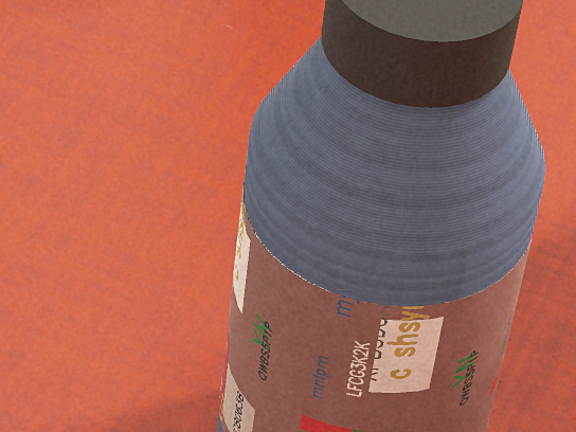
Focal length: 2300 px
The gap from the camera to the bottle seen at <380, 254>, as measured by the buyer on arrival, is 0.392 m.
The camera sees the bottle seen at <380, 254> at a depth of 0.392 m.
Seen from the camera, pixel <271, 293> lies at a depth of 0.412 m.
